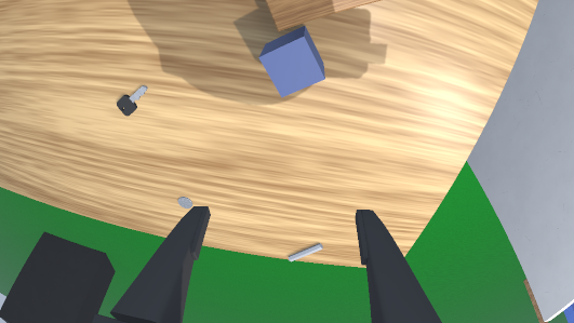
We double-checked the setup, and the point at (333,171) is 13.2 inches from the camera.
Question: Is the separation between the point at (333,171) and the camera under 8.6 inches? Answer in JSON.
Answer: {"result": false}

